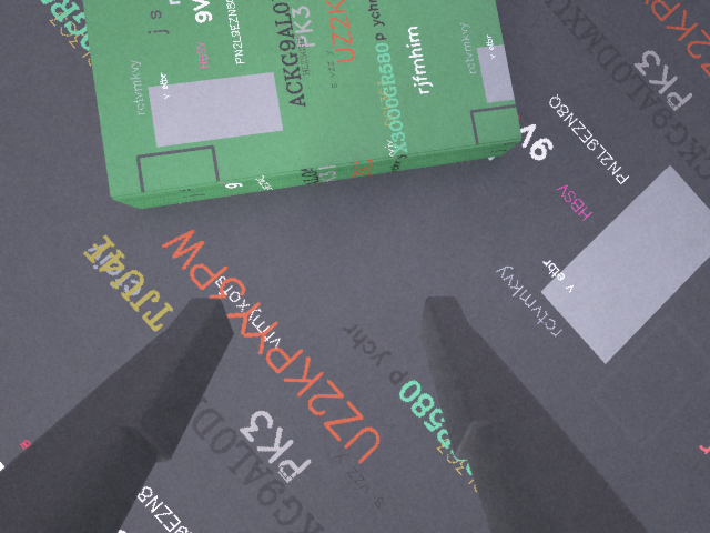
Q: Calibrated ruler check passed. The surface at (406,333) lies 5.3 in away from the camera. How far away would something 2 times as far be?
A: 10.6 in
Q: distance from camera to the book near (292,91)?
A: 4.7 in
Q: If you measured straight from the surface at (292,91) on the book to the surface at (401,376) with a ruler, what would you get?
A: 5.9 in
